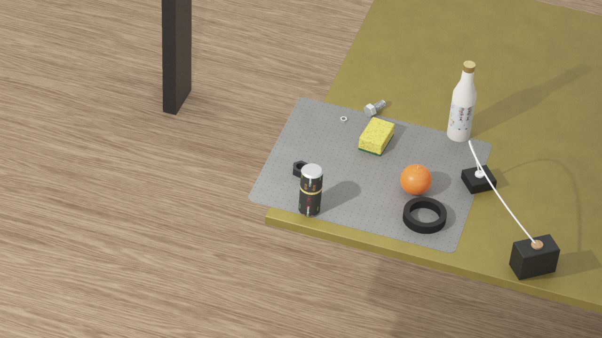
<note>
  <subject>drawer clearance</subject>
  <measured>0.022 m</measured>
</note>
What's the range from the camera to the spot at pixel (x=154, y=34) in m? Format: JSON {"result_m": 5.67}
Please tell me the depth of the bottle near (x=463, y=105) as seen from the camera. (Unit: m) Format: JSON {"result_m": 3.91}
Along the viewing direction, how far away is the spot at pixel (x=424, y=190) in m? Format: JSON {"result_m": 3.8}
